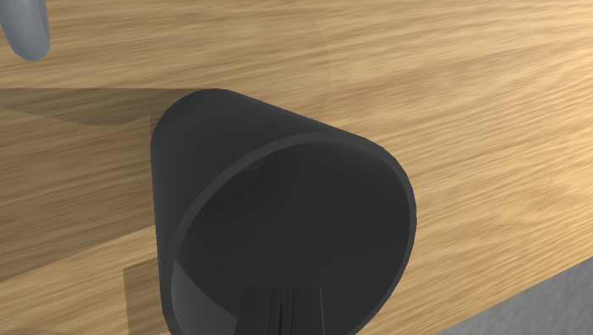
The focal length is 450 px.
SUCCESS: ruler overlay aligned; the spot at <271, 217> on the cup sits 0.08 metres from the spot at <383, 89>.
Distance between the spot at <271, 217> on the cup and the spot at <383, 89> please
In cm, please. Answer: 8 centimeters
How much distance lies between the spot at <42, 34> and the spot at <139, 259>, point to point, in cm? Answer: 11.1 centimeters
